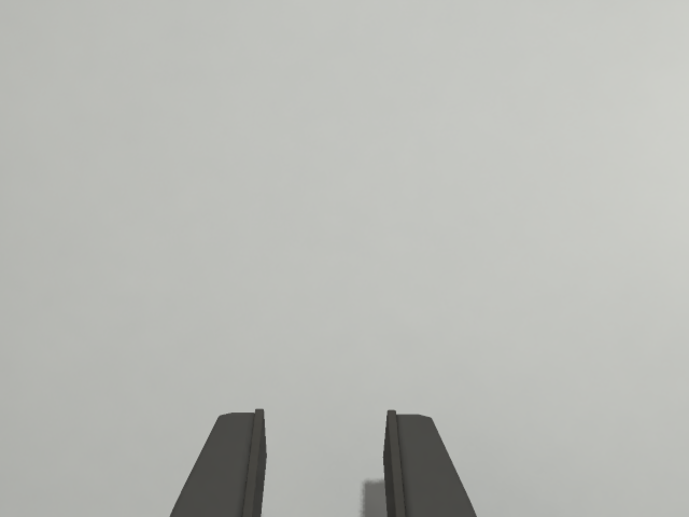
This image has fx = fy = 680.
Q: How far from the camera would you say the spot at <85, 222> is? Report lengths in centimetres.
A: 15 centimetres
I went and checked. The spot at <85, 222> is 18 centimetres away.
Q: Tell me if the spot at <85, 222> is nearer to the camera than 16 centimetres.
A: no
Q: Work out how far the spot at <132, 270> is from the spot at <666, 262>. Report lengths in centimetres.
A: 12.2 centimetres
